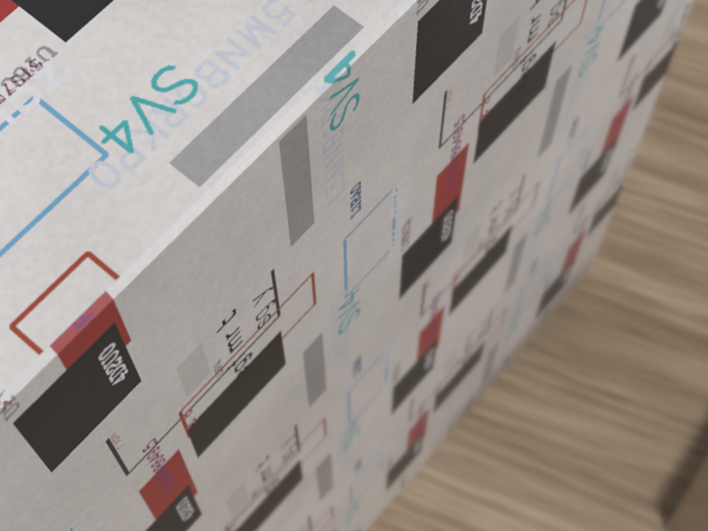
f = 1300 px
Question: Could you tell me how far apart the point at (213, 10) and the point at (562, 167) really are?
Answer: Around 12.3 centimetres

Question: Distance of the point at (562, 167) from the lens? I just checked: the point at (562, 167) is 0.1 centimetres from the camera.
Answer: About 24.3 centimetres, going by the photo. Is 0.1 centimetres a typo?

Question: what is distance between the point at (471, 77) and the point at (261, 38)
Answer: Around 4.1 centimetres

